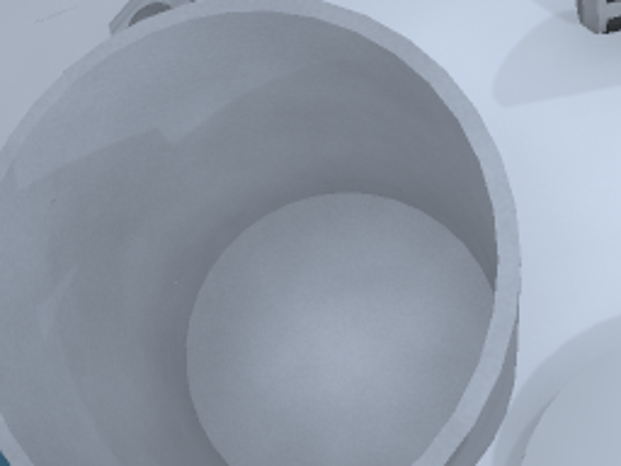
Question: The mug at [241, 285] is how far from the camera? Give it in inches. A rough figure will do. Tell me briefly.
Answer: Maybe 9in.

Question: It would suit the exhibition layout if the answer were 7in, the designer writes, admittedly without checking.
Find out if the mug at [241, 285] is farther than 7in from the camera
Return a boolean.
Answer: True

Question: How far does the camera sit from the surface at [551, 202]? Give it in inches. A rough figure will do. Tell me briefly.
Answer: Looks like 9in.

